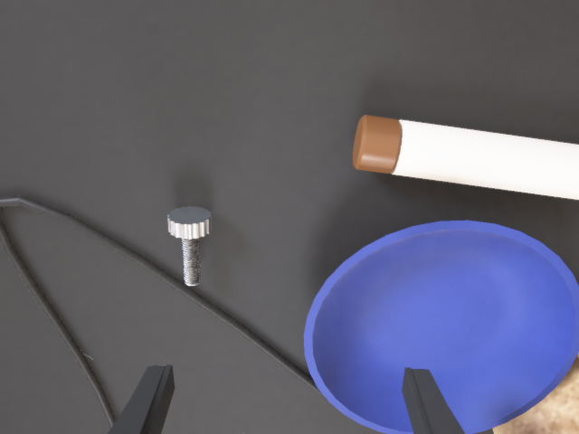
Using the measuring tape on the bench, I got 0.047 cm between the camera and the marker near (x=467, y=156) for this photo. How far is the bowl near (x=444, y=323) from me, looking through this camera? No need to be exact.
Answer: Approx. 18 cm
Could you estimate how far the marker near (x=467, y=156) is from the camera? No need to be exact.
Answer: That 0.047 cm doesn't fit this picture. I'd estimate 14 cm.
